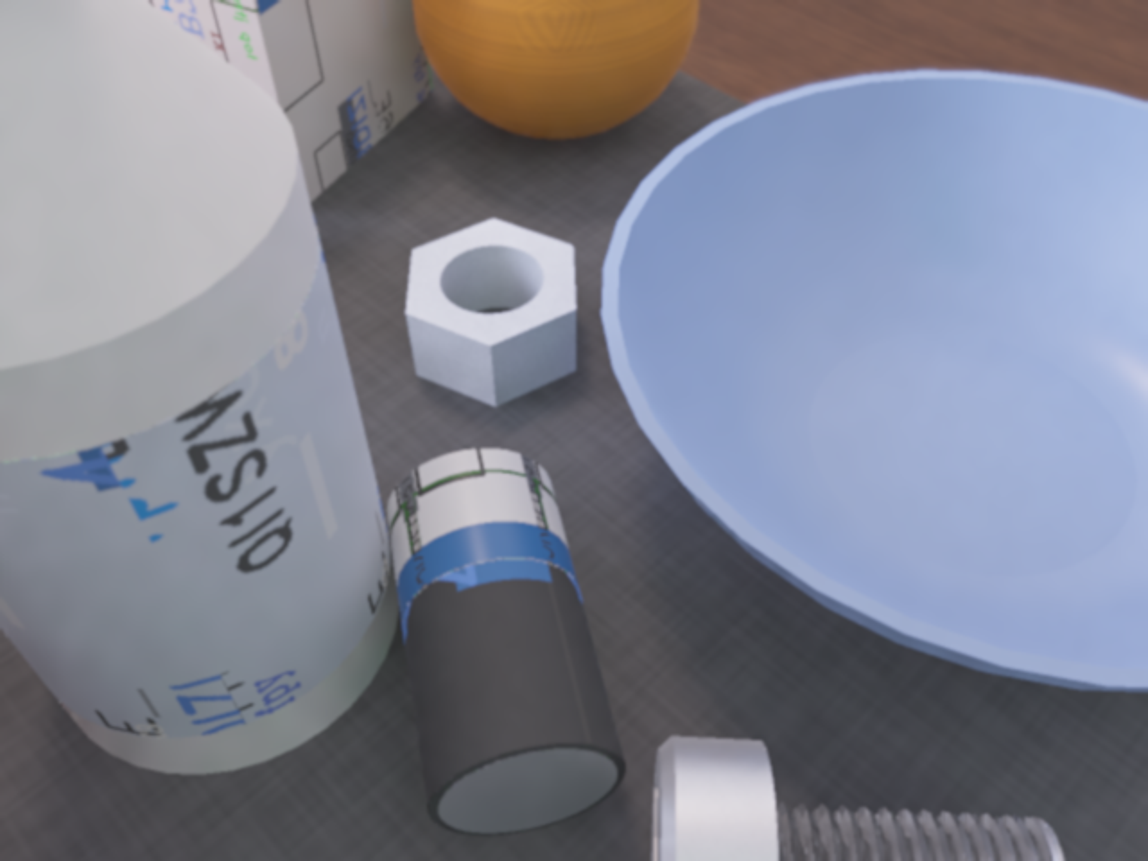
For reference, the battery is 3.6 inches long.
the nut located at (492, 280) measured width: 2 inches
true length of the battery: 3.6 inches
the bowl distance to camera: 13.7 inches
